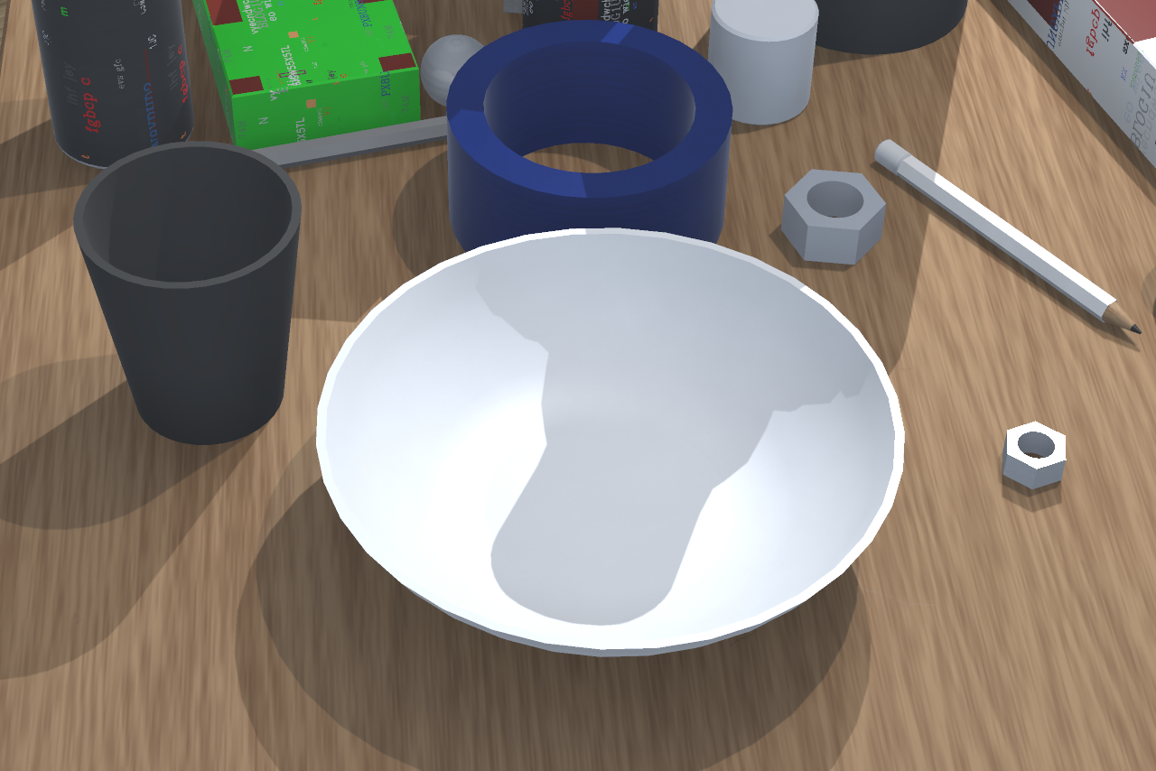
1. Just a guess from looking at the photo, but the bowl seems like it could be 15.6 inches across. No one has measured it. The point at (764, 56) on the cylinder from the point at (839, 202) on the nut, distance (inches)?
2.6 inches
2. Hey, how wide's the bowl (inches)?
7.2 inches
